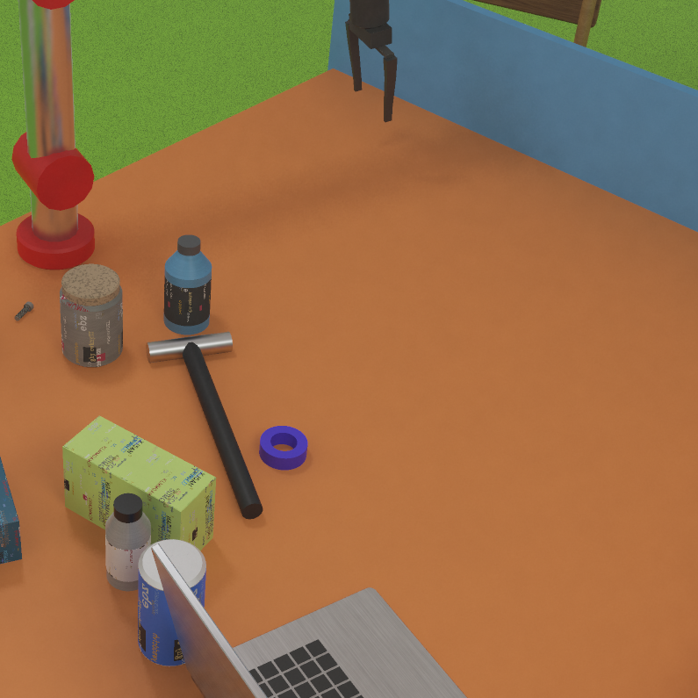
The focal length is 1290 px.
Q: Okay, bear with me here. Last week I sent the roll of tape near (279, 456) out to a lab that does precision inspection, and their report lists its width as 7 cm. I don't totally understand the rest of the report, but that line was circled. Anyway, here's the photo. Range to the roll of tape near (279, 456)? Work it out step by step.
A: Real span = 7.0 cm, as given
Edge pixels: (260, 445), (306, 450)
Apparent span = √((306 - 260)² + (450 - 445)²) = 46 px
Depth = focal length × real span / apparent span = 1290 × 7.0 / 46 = 196.3 cm
